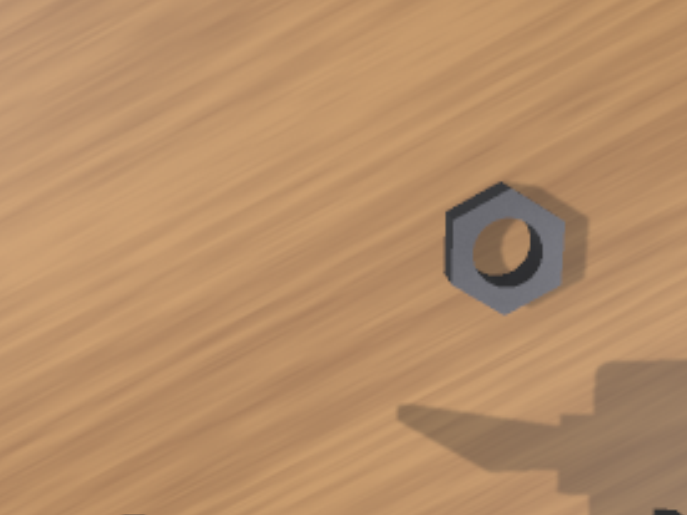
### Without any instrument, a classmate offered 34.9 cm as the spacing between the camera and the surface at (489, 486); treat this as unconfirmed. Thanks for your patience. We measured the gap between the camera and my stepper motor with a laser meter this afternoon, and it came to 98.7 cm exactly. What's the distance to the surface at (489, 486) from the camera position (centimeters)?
25 cm

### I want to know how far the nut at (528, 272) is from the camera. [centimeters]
22.9 cm

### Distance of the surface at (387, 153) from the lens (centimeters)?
23.2 cm

